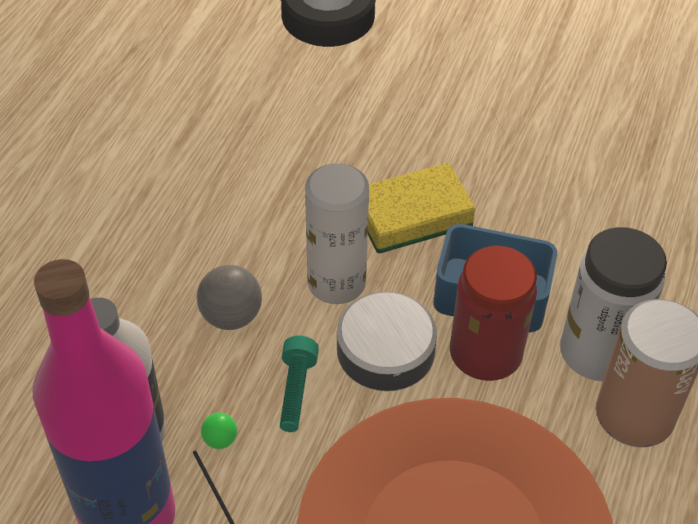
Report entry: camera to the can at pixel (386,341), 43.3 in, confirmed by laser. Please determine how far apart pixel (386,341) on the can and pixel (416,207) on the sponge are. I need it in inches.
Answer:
~6.8 in
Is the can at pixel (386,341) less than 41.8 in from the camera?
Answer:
No
